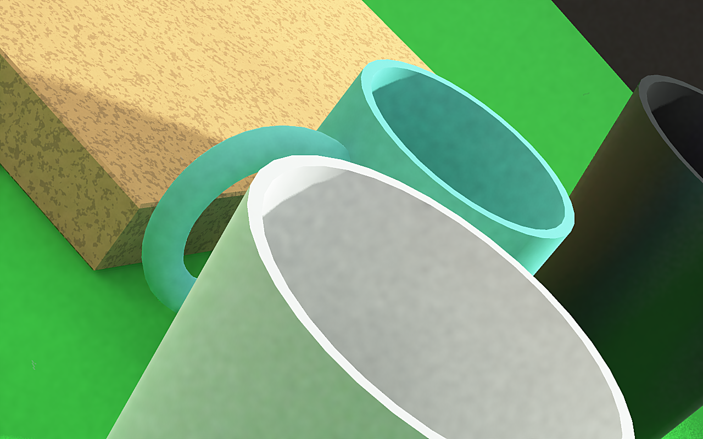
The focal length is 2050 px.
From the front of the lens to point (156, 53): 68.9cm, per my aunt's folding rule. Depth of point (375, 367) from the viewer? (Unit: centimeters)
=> The depth is 48 cm.
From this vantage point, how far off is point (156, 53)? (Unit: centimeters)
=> I'll go with the given 68.9 cm.
